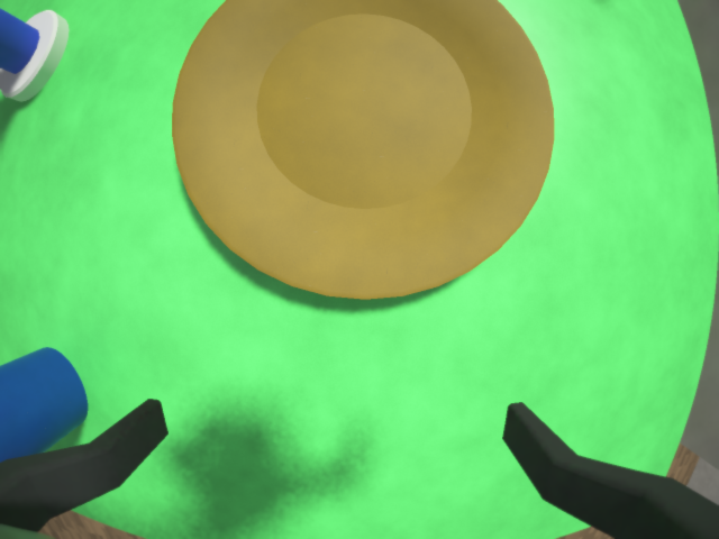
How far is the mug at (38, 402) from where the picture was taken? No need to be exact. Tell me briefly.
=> In camera coordinates, the mug at (38, 402) has a depth of 6 inches.
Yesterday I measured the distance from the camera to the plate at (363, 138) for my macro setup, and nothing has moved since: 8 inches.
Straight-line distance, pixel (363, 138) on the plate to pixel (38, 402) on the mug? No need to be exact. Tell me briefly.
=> Between pixel (363, 138) on the plate and pixel (38, 402) on the mug, the distance is 12 inches.
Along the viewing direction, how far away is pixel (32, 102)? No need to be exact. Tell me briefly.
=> The depth of pixel (32, 102) is 8 inches.
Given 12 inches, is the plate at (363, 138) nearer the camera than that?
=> yes
